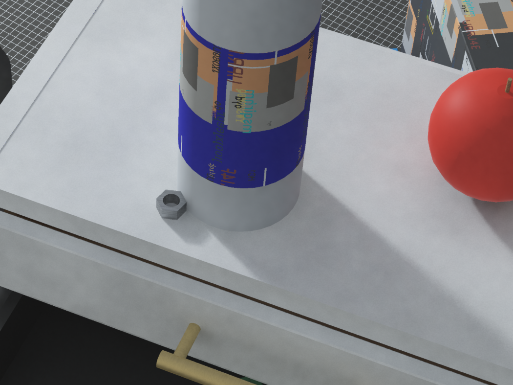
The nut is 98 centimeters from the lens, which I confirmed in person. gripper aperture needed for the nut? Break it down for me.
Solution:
Depth ≈ 98.0 cm (from the question)
Endpoints: (156, 203), (186, 206)
Span in the image = √((186 − 156)² + (206 − 203)²) = 30 px
Focal length ≈ 1630 px
True span = depth × span in the image ÷ focal length = 98.0 × 30 ÷ 1630 = 1.8 cm
